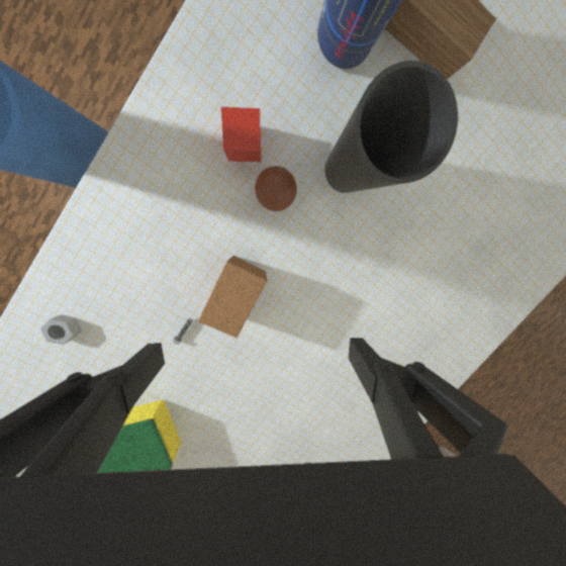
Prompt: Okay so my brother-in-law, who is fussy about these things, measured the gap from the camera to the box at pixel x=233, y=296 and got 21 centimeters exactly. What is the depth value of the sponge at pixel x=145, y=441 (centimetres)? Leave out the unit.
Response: 25.4

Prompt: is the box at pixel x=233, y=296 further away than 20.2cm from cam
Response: Yes.

